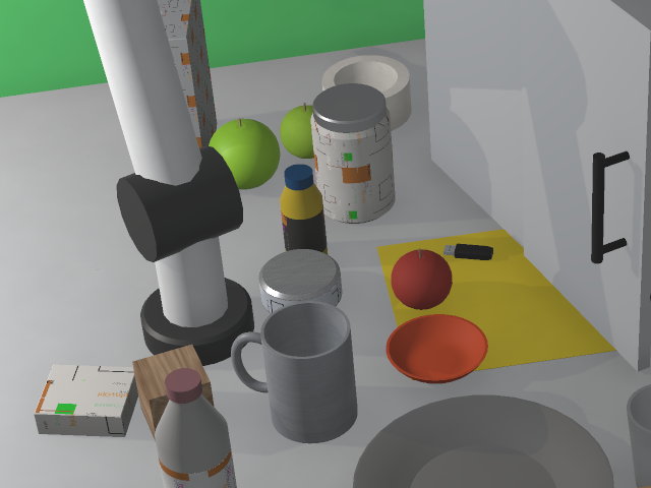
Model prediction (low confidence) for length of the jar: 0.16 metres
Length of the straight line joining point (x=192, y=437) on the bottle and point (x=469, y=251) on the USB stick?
0.5 metres
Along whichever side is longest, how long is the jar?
0.15 metres
